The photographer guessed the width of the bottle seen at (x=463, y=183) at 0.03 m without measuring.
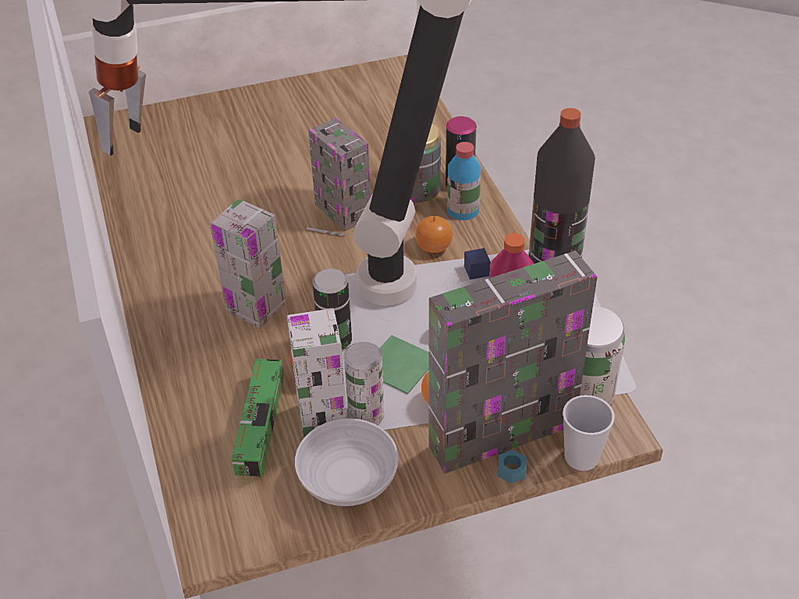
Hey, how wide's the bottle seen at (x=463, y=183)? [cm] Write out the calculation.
Depth ≈ 187.3 cm
Opposite edges: (448, 180), (480, 181)
Size in the image = √((480 - 448)² + (181 - 180)²) = 32 px
Focal length ≈ 1090 px
True size = depth × size in the image / focal length = 187.3 × 32 / 1090 = 5.5 cm
